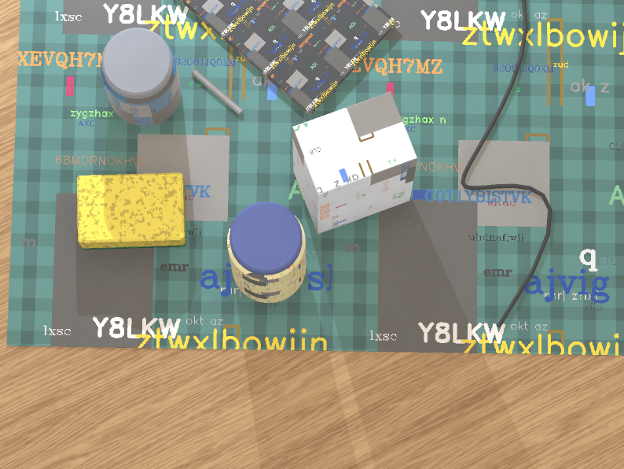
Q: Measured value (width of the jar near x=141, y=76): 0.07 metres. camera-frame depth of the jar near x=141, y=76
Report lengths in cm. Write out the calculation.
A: Actual size = 7.0 cm (given)
Opposite edges: (105, 85), (177, 68)
Size in the image = sqrt((177 - 105)^2 + (85 - 68)^2) = 74 px
Focal length ≈ 2150 px
Depth = focal length * actual size / size in the image = 2150 * 7.0 / 74 = 203.4 cm
